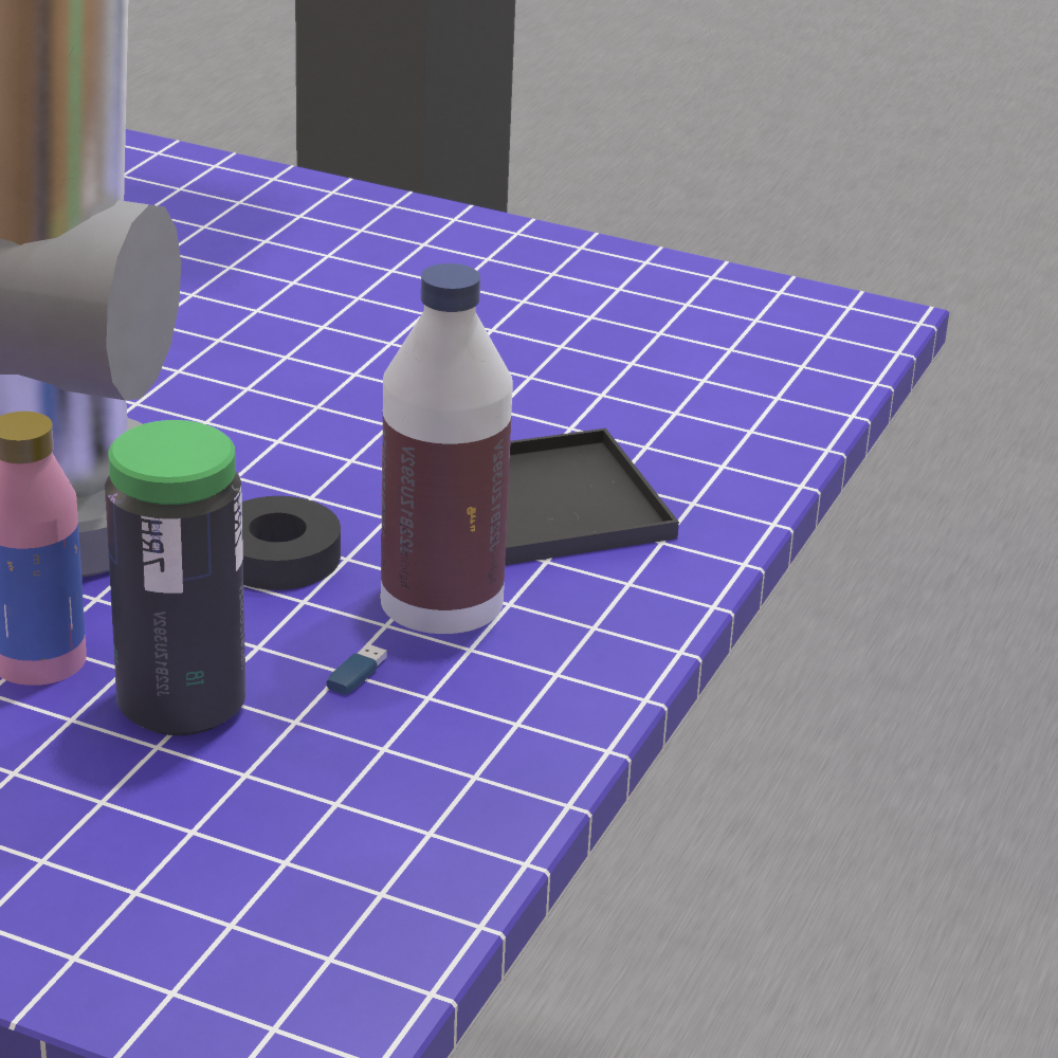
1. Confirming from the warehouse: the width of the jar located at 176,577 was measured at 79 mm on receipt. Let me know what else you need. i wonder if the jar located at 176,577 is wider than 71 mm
Yes
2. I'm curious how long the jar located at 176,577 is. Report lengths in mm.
196 mm.
